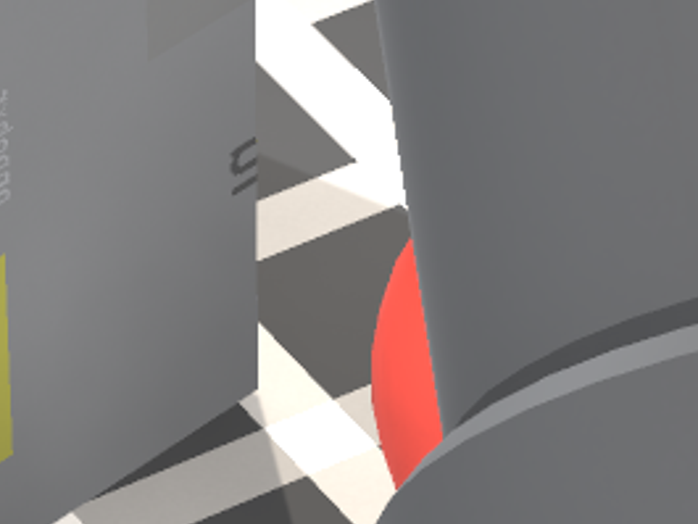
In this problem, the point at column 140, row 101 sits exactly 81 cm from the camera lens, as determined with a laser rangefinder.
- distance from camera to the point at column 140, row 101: 81 cm
